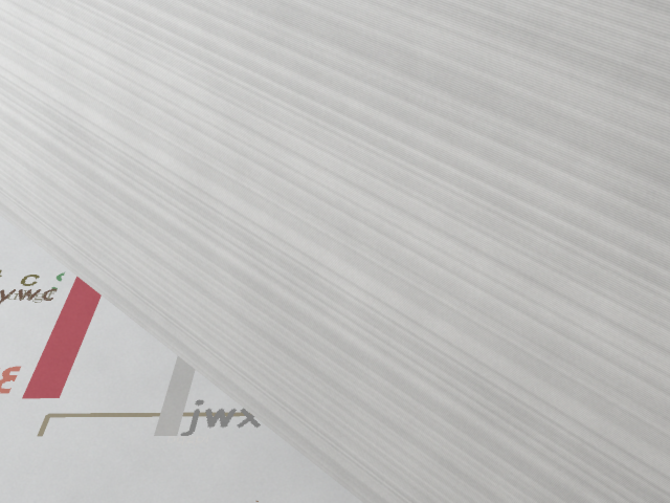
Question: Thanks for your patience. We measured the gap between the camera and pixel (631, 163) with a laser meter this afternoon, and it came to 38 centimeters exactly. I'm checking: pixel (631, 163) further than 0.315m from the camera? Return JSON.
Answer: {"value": true}

